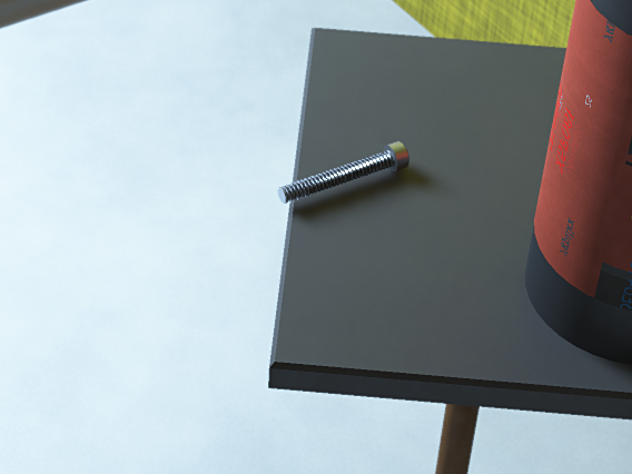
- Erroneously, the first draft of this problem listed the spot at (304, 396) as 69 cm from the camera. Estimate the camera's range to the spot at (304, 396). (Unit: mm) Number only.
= 543
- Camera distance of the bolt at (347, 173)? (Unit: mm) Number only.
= 365
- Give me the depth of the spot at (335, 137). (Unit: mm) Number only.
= 381
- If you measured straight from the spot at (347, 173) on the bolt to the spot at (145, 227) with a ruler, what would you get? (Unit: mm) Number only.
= 244
